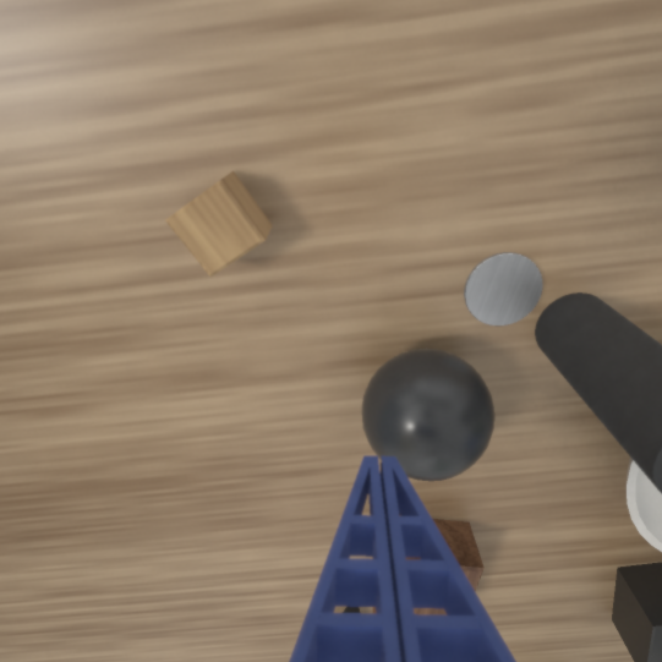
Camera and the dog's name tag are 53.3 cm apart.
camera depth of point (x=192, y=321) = 17.1 cm
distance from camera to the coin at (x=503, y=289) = 16.4 cm
